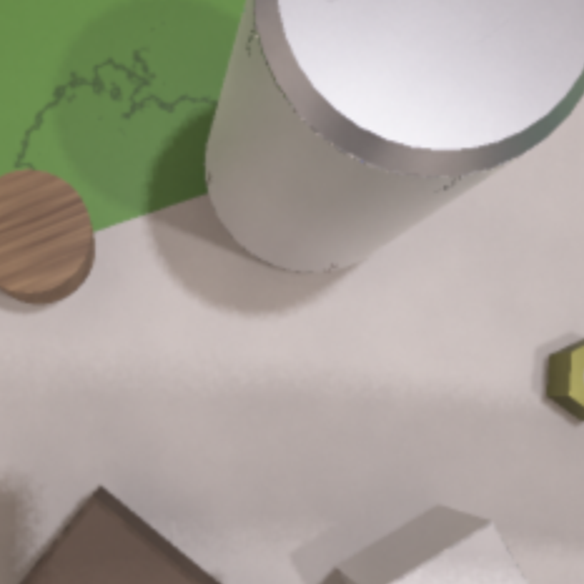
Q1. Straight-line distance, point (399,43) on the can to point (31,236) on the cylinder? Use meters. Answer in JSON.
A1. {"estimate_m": 0.122}

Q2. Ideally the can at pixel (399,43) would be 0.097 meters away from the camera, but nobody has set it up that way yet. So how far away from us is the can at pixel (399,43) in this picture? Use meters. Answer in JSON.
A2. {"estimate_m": 0.154}

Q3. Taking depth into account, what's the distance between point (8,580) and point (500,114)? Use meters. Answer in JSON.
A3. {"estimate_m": 0.198}

